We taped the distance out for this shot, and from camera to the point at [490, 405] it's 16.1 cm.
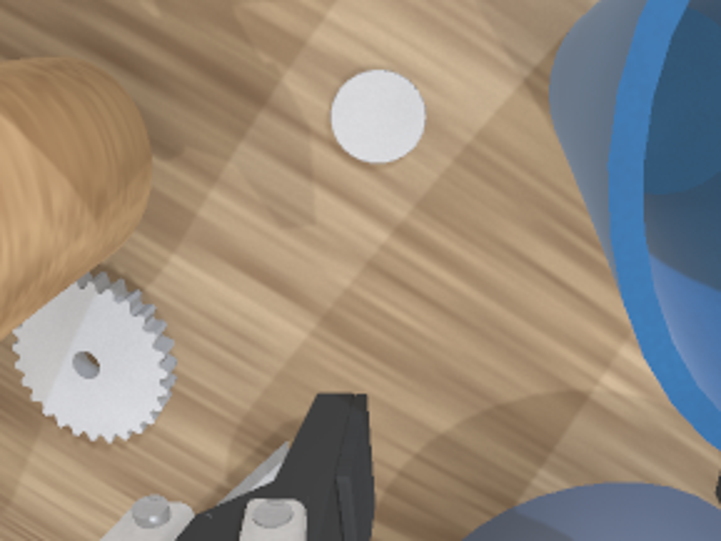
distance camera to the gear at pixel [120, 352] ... 15.8 cm
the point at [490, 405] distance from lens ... 16.1 cm
